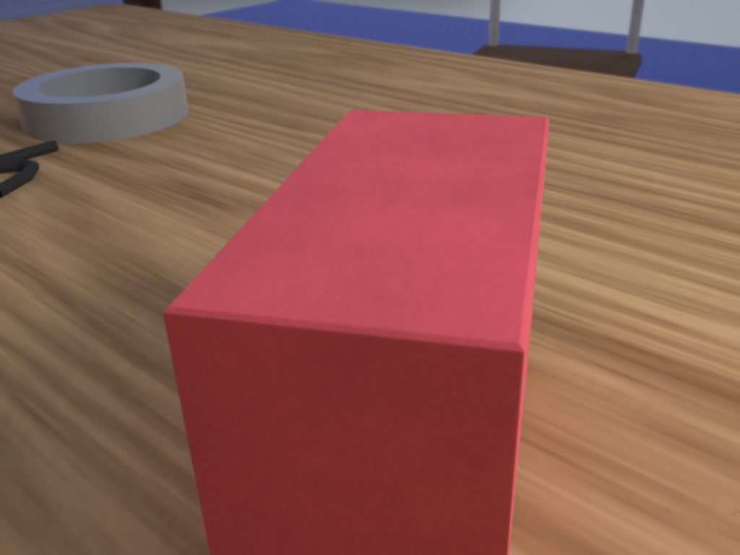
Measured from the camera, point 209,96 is 52.5 cm away.
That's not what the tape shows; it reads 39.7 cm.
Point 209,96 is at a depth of 39.7 cm.
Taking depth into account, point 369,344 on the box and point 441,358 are 0.8 cm apart.
